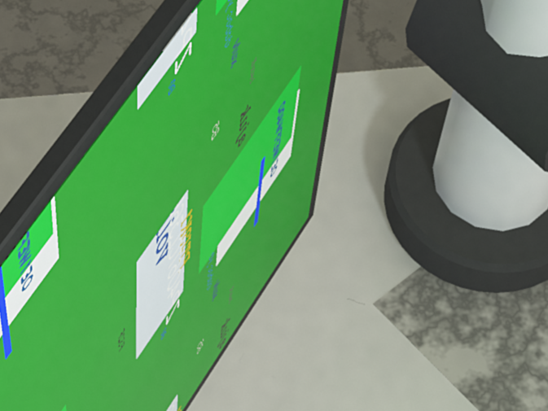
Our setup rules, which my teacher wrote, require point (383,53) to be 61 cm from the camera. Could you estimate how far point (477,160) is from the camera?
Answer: 110 cm
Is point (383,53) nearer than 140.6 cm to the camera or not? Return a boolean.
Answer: false
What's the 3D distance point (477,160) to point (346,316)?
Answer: 13.8 cm
